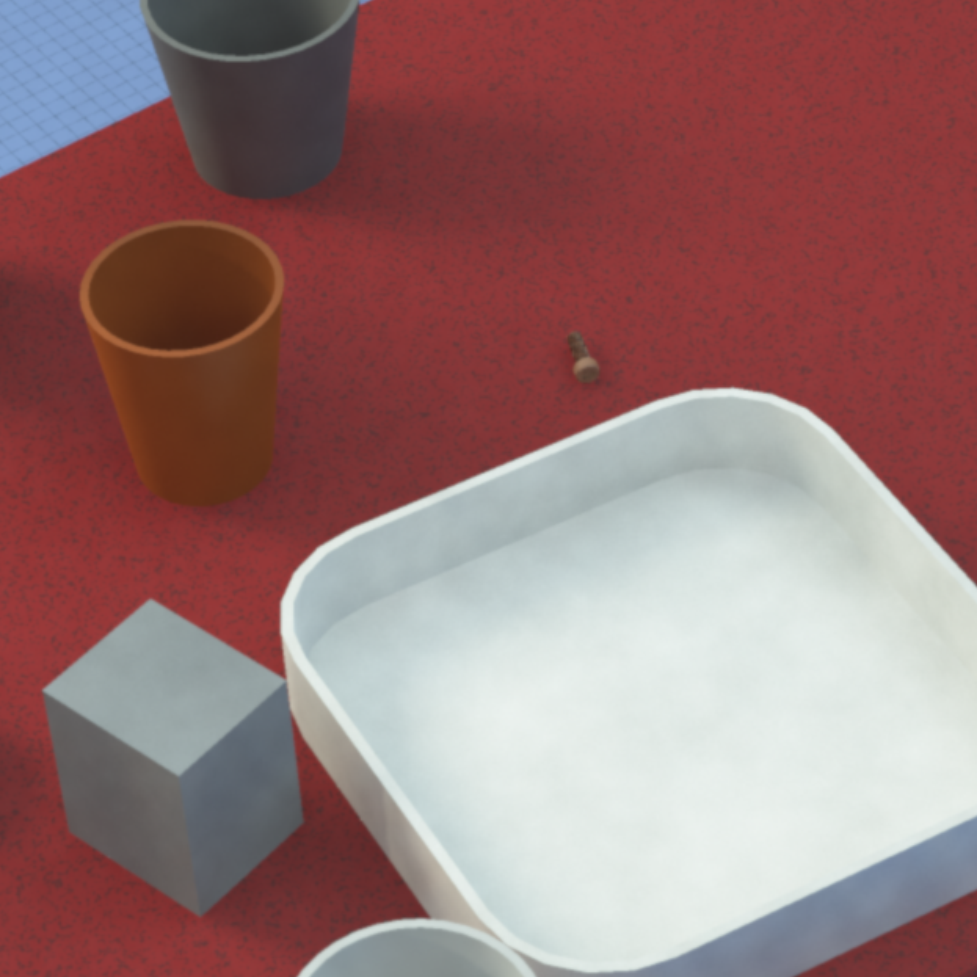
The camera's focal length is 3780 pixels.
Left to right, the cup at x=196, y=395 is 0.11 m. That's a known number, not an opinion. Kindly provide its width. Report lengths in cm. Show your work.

Physical size ≈ 11.0 cm (given)
Answer: 11.0 cm
